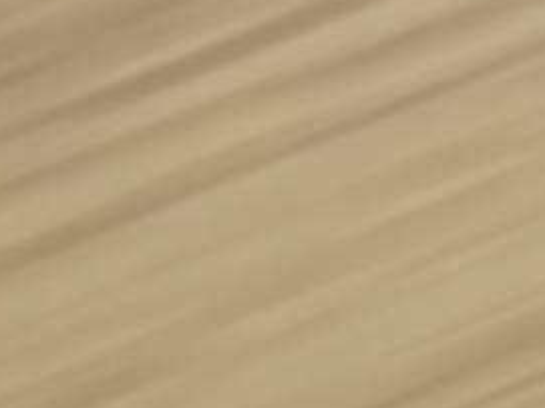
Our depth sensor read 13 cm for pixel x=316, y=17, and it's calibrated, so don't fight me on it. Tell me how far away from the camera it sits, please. 13 cm
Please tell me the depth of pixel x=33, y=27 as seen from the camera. 12.9 cm
